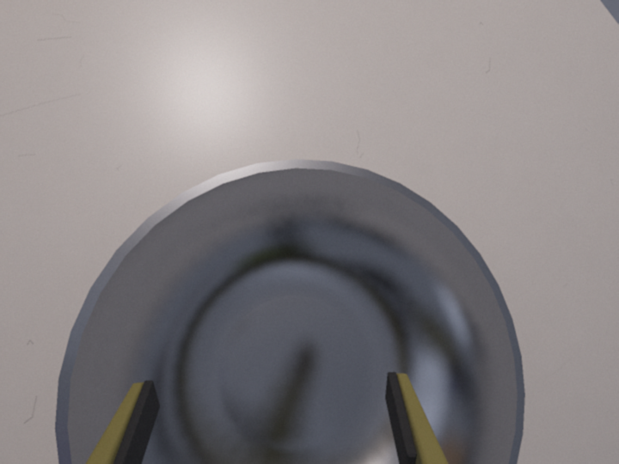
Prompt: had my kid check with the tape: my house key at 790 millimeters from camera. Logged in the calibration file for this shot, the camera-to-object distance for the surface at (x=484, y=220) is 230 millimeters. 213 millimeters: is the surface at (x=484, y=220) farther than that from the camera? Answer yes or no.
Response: Yes.

